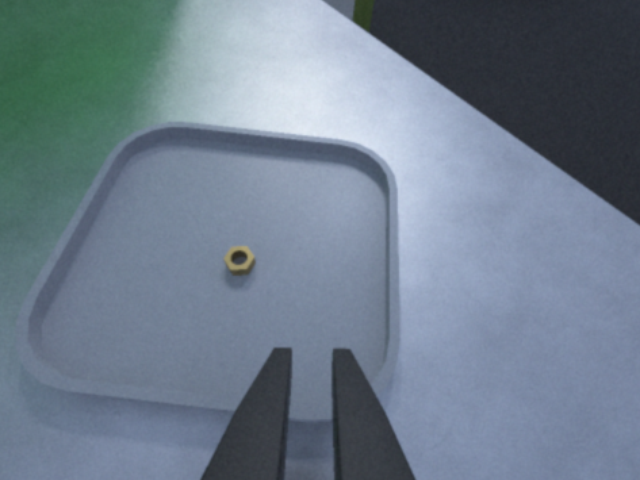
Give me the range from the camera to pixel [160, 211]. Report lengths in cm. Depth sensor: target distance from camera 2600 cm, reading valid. 2600 cm can't be right. It looks like about 23.9 cm.
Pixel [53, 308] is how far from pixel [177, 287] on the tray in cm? Around 6.8 cm.
